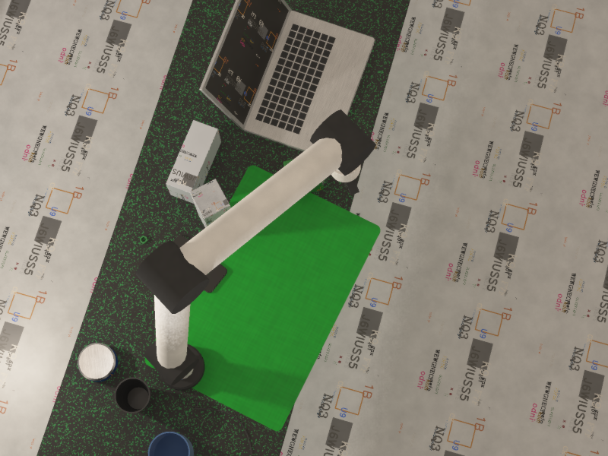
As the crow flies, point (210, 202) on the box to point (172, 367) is 36 cm.
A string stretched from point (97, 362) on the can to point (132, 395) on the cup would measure 11 cm.
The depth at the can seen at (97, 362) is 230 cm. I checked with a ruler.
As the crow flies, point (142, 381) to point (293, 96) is 77 cm.
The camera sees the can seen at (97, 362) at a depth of 230 cm.
